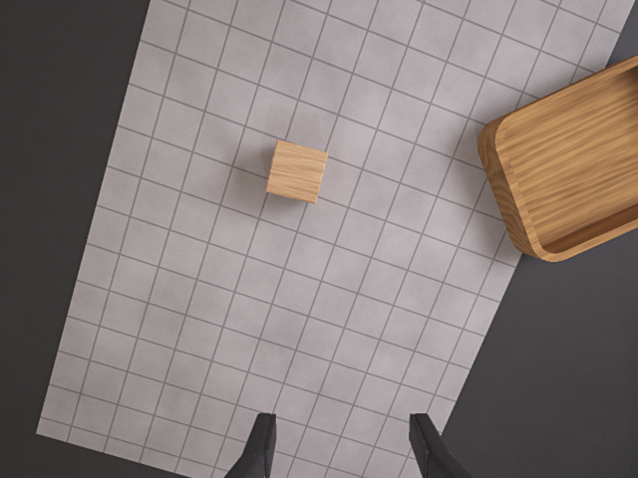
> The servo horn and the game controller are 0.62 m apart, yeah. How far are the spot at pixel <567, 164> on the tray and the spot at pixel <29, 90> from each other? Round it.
0.44 m
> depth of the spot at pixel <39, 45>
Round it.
0.28 m
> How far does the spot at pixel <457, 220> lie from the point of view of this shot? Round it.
0.31 m
